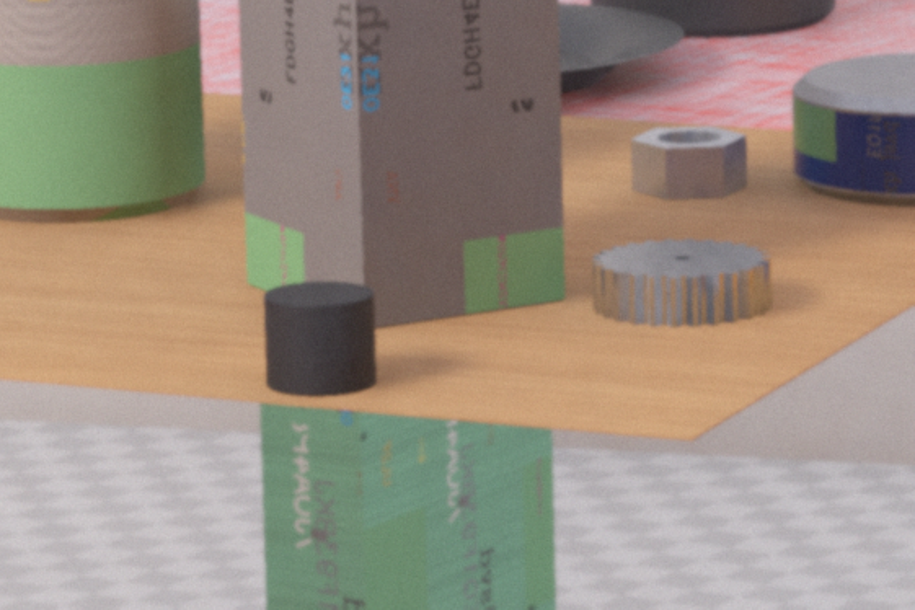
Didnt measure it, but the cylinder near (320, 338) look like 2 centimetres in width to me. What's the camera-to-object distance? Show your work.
Physical size ≈ 3.1 cm
Edges: (265, 338), (374, 338)
Size in pixels = 374 - 265 = 109 px
Focal length ≈ 6580 px
Depth = focal length × physical size / size in pixels = 6580 × 3.1 / 109 = 187.1 cm
